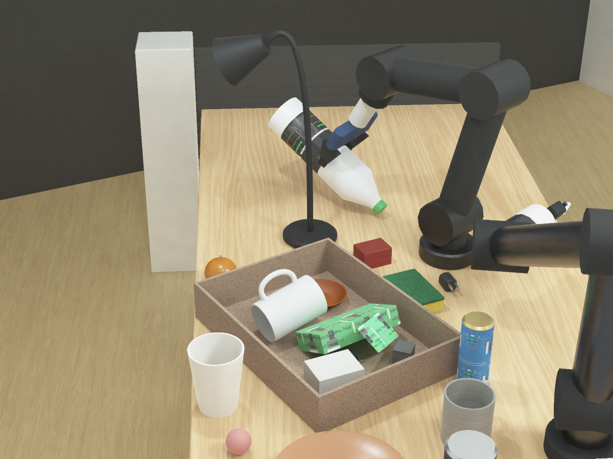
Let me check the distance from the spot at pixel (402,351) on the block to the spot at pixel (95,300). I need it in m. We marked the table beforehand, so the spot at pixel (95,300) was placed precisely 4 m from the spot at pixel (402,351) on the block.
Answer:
4 m
